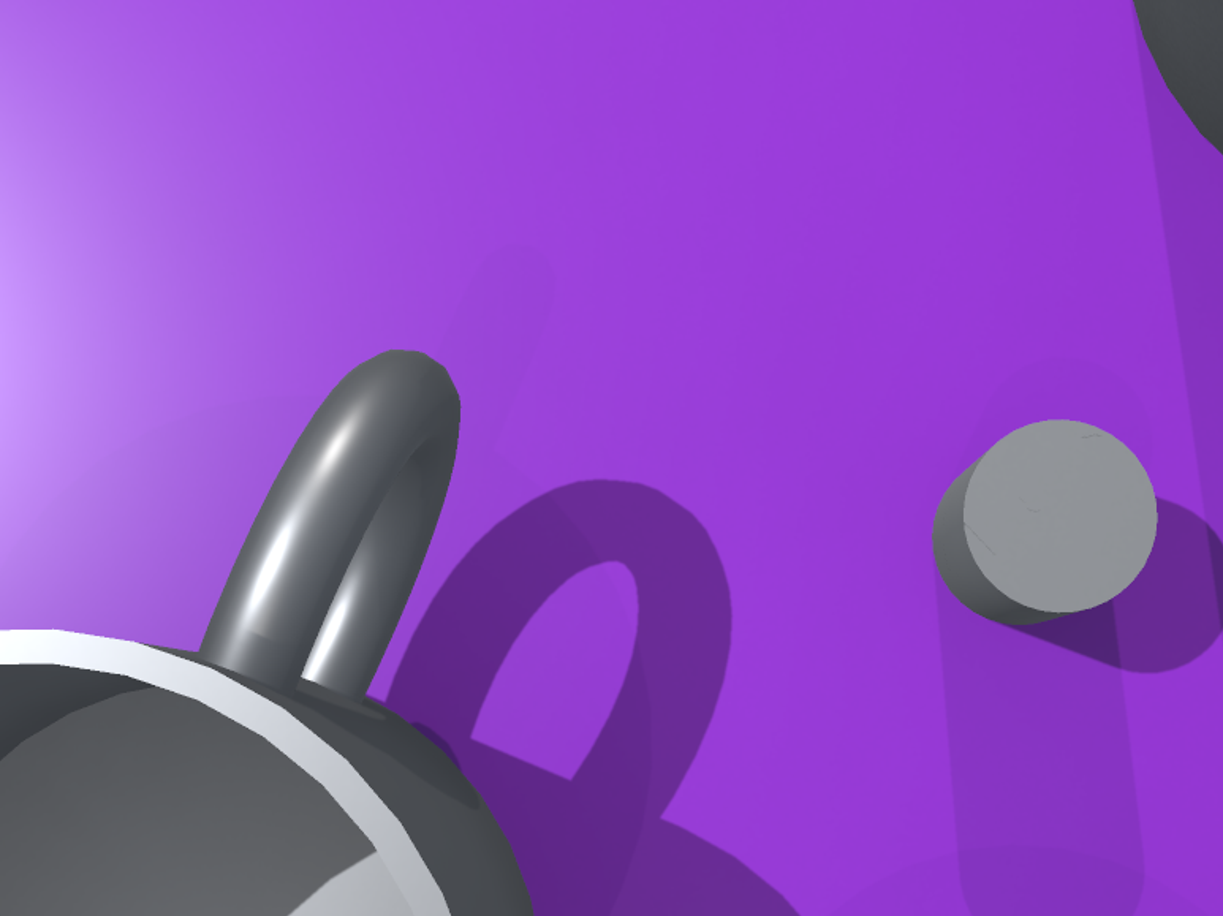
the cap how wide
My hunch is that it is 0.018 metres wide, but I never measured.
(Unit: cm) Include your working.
Depth ≈ 23.5 cm
Edge pixels: (1017, 431), (1069, 612)
Size in the image = √((1069 − 1017)² + (612 − 431)²) = 188 px
Focal length ≈ 2110 px
Actual size = depth × size in the image ÷ focal length = 23.5 × 188 ÷ 2110 = 2.1 cm
